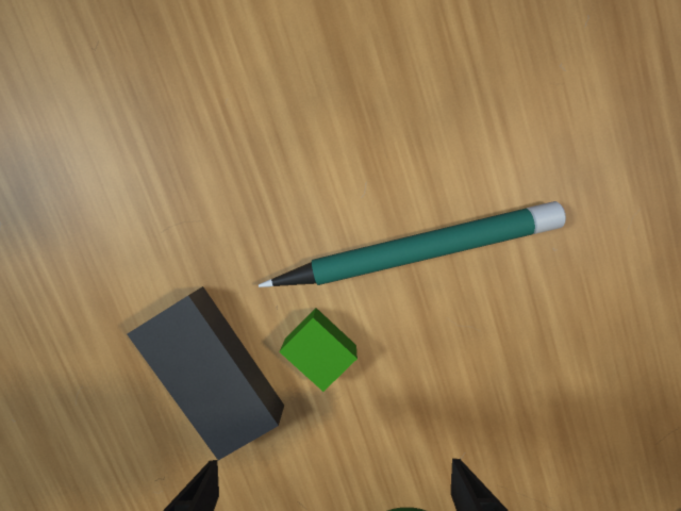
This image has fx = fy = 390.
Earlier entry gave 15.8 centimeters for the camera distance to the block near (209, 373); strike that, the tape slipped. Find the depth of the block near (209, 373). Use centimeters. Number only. 18.7
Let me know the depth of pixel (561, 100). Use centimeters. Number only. 18.4
